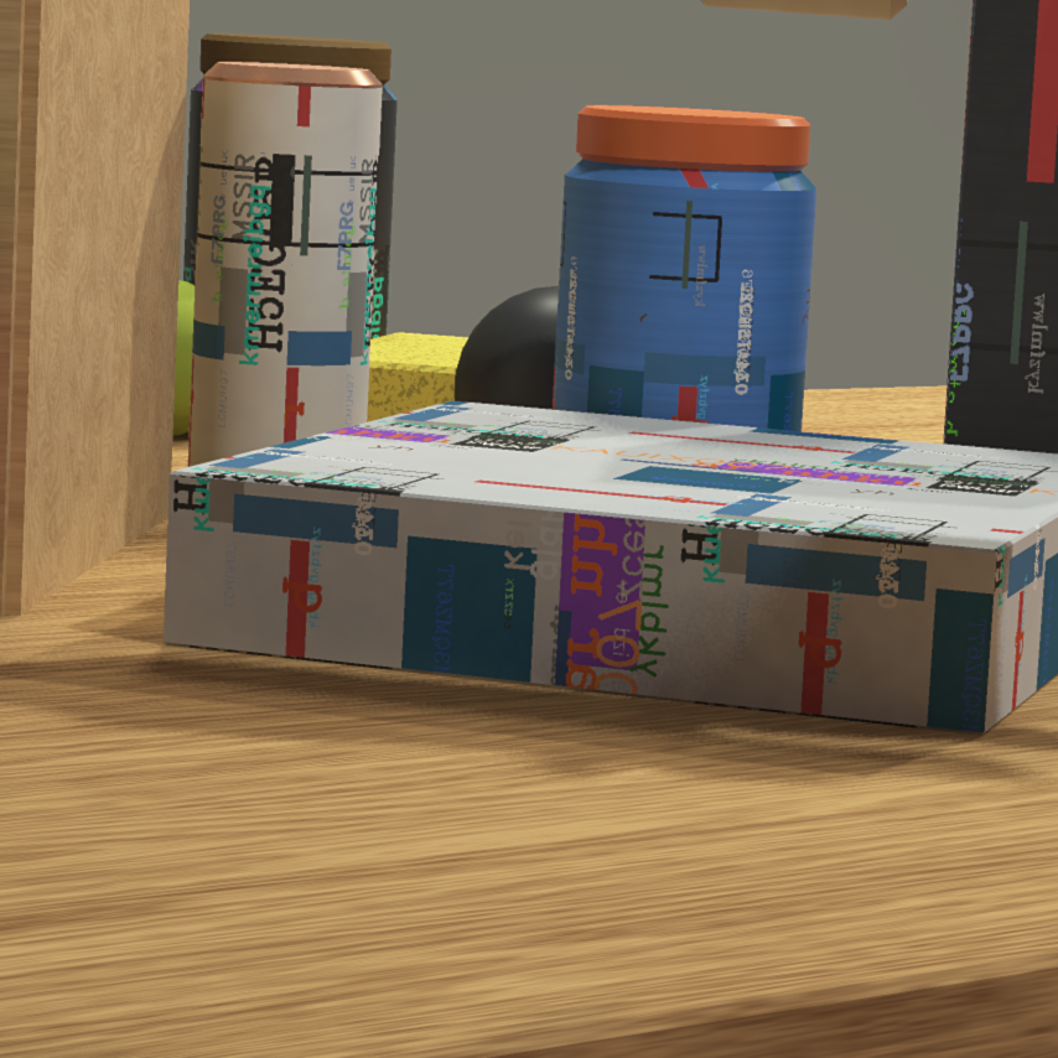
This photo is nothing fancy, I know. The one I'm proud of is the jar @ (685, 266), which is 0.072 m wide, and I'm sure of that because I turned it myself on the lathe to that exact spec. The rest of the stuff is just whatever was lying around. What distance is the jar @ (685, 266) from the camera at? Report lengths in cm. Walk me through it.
Physical span = 7.2 cm (as stated)
Edges: (560, 258), (810, 273)
Span in pixels = √((810 − 560)² + (273 − 258)²) = 250 px
Focal length ≈ 3840 px
Distance from the camera = focal length × physical span ÷ span in pixels = 3840 × 7.2 ÷ 250 = 110.6 cm
